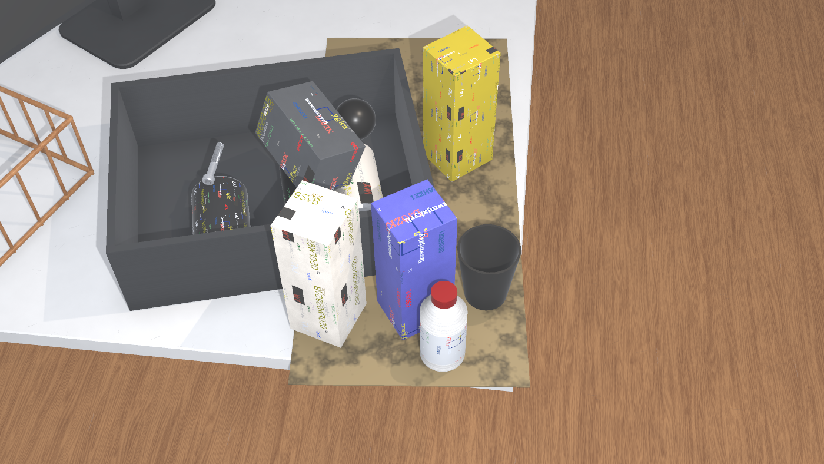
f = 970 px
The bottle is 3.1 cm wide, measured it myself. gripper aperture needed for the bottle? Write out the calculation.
Physical span = 3.1 cm (given)
There's nothing to calculate: the width is 3.1 cm.
